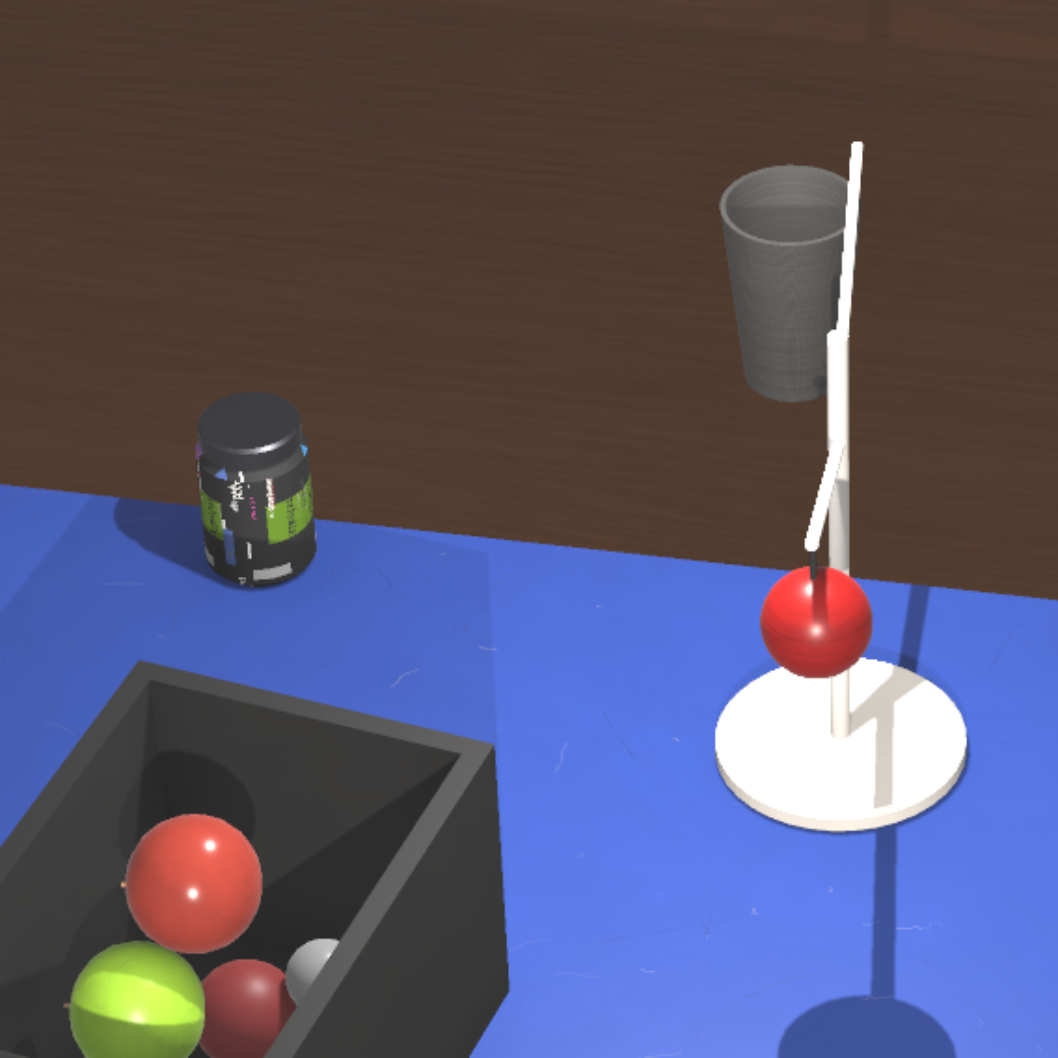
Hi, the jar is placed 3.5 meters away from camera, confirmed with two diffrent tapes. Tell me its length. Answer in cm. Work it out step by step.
Depth ~ 350.0 cm (from the question)
Edge pixels: (246, 391), (263, 584)
Size in the image = sqrt((263 - 246)**2 + (584 - 391)**2) = 194 px
Focal length ~ 5310 px
True size = depth * size in the image / focal length = 350.0 * 194 / 5310 = 12.8 cm
